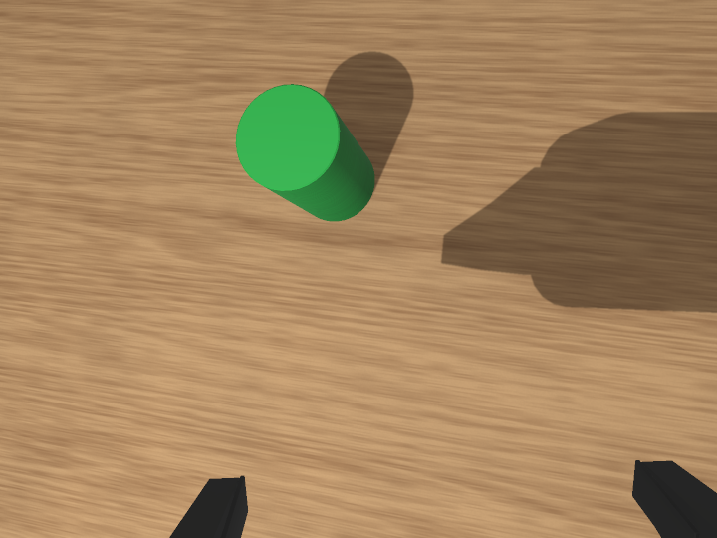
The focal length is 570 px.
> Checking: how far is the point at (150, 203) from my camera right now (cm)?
29.3 centimetres
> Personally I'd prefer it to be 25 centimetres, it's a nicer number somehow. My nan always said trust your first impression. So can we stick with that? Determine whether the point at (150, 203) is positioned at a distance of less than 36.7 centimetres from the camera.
yes
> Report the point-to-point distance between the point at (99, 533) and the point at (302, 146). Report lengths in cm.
22.5 centimetres
